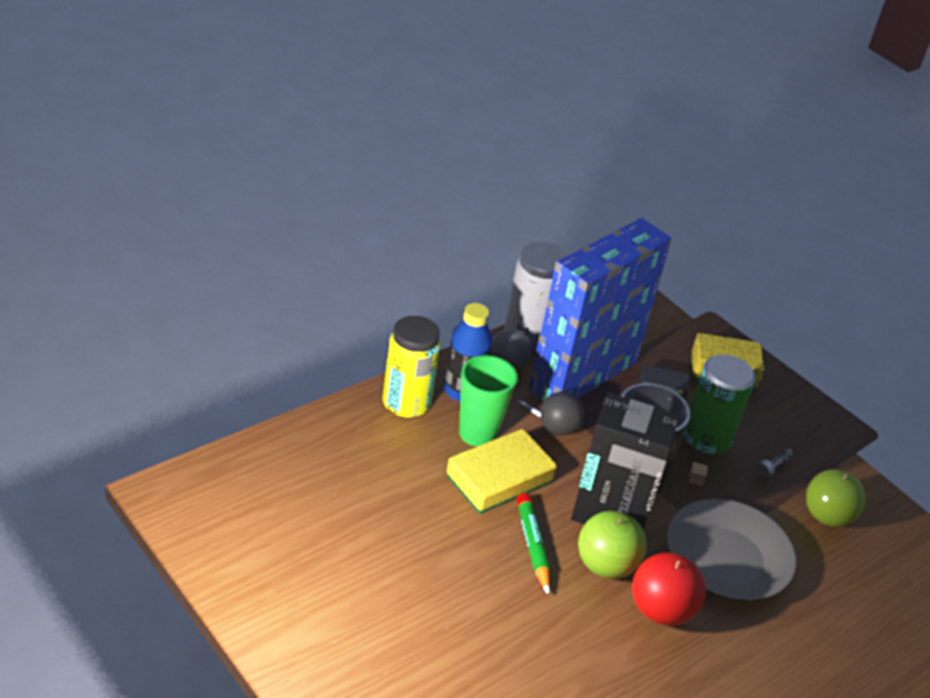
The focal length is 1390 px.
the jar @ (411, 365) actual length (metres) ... 0.13
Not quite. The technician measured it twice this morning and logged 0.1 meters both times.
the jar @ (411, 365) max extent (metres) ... 0.1
